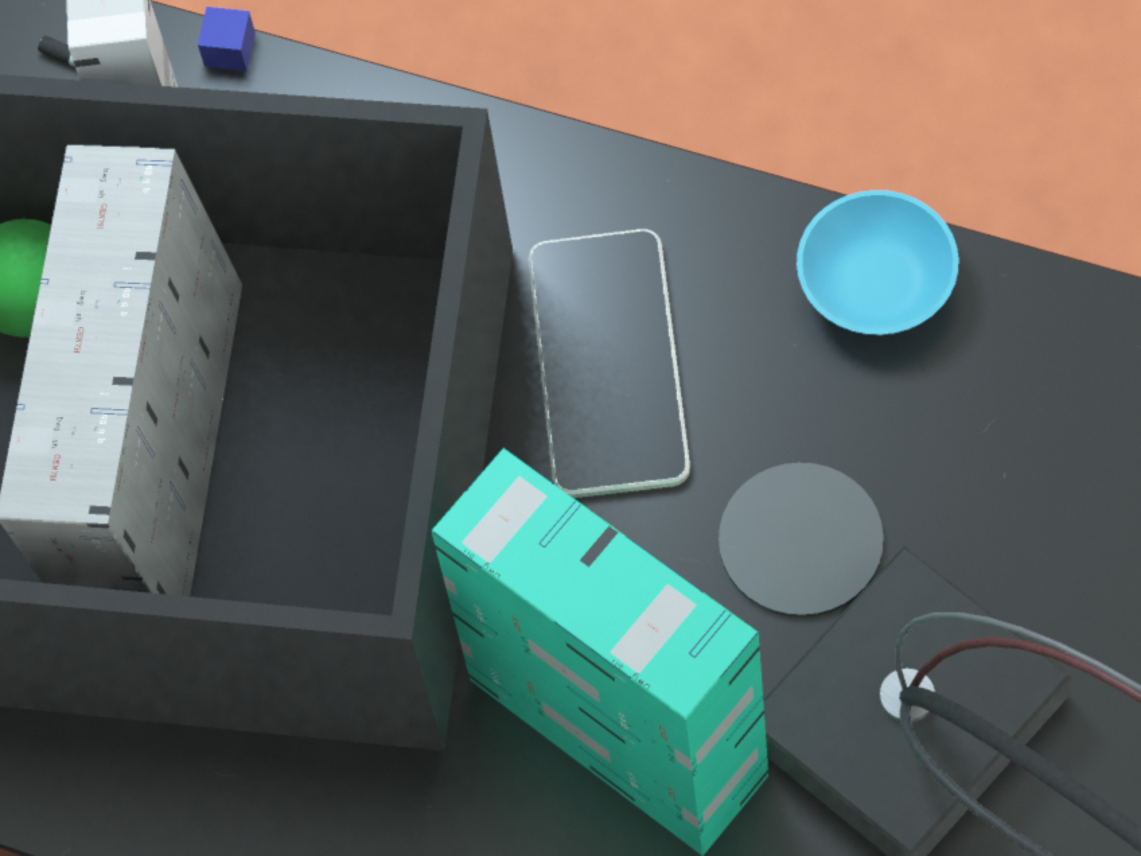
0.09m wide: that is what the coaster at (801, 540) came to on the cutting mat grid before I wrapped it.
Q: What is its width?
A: 0.09m.
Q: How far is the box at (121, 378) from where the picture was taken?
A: About 2.12m.
